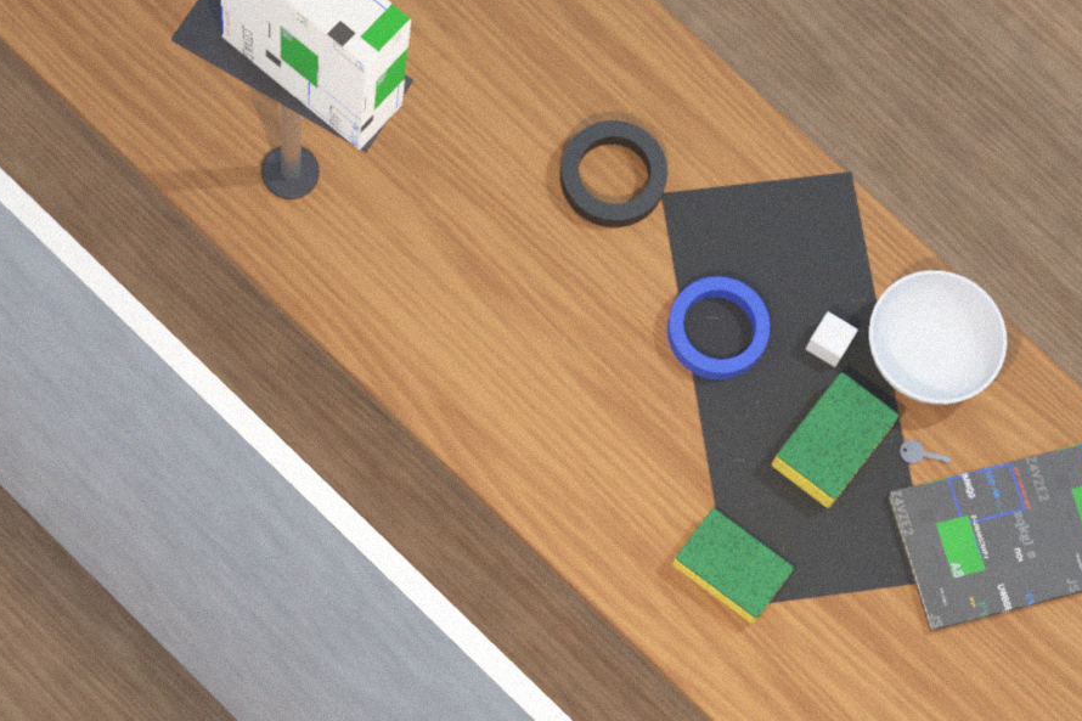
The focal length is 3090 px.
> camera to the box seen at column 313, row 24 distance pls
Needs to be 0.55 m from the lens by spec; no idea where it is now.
2.73 m
